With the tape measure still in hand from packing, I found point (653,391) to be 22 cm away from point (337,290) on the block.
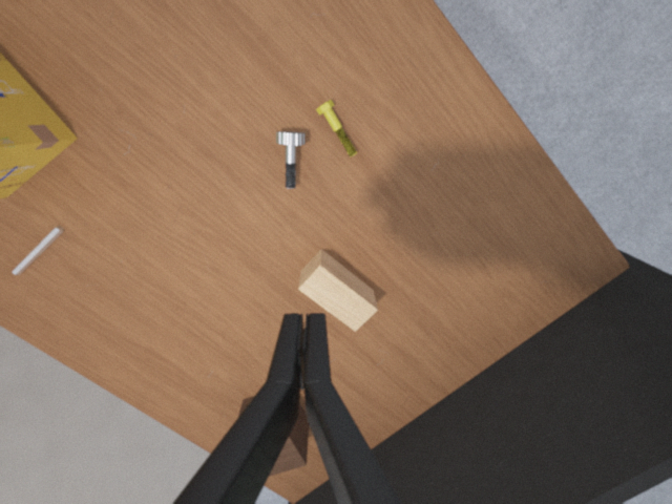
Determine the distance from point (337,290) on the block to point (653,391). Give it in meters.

0.22

